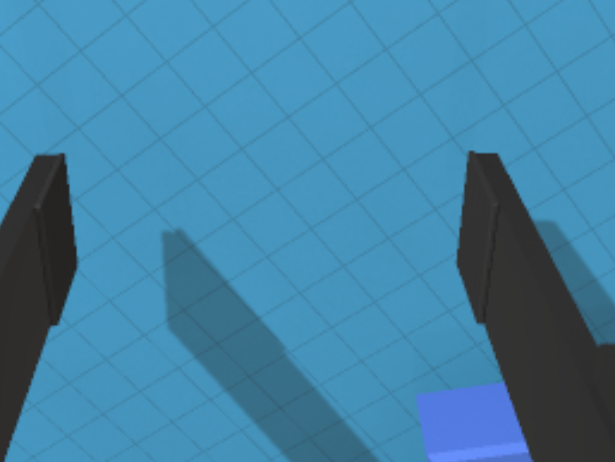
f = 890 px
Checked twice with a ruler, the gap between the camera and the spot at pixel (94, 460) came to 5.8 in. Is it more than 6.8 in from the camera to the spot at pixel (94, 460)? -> No
